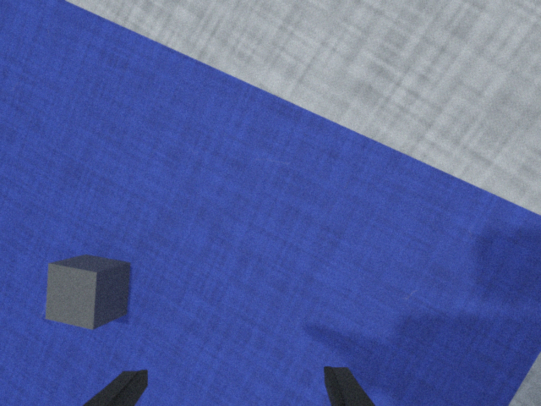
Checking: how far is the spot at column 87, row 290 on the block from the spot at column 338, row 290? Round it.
About 13 centimeters
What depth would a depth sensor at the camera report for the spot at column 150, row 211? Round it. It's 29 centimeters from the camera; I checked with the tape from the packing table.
29 centimeters
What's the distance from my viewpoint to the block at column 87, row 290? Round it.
About 27 centimeters
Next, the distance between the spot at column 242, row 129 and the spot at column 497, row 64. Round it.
About 12 centimeters
